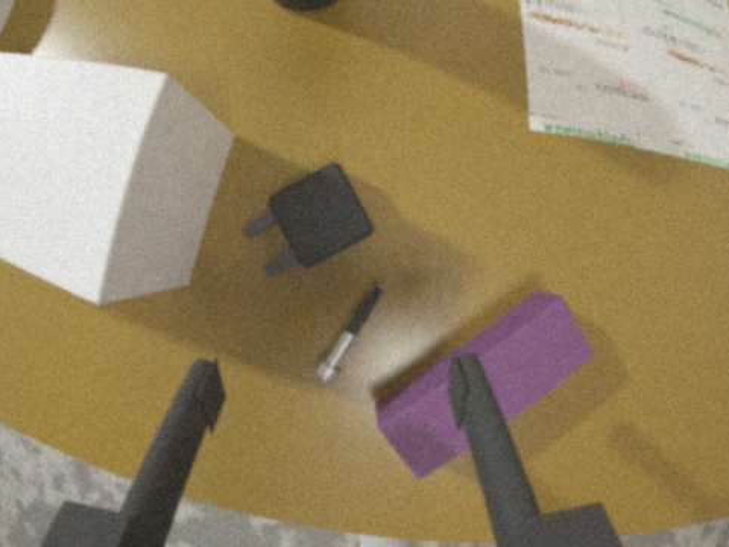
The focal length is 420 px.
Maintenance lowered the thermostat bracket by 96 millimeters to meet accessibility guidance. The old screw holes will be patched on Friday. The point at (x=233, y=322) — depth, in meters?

0.218

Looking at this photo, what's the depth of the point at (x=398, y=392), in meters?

0.214

